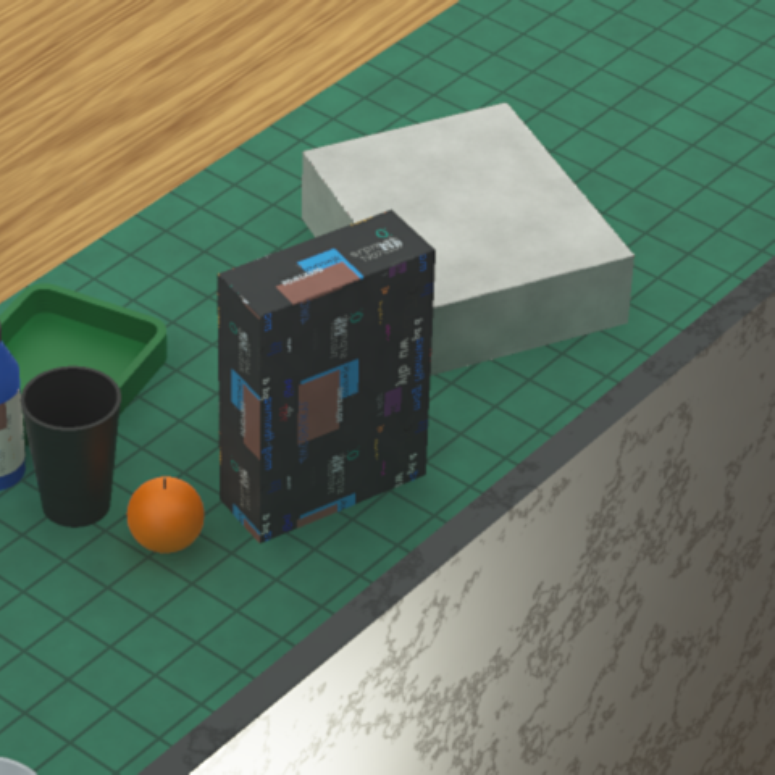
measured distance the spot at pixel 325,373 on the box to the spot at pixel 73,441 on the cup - 0.7 feet.
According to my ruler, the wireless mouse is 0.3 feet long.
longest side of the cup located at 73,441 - 0.4 feet.
